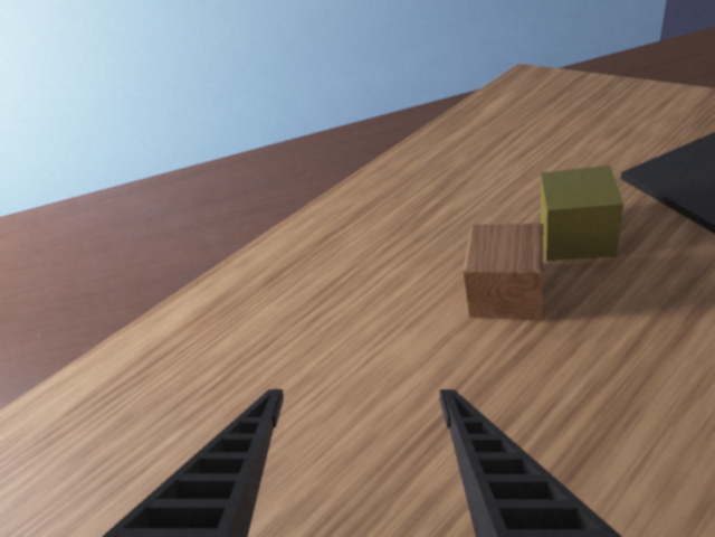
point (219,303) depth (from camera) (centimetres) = 34.3
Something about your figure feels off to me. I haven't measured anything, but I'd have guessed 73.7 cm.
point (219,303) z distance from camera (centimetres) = 34.3
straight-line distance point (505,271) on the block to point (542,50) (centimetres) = 57.7
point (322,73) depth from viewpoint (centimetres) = 69.3
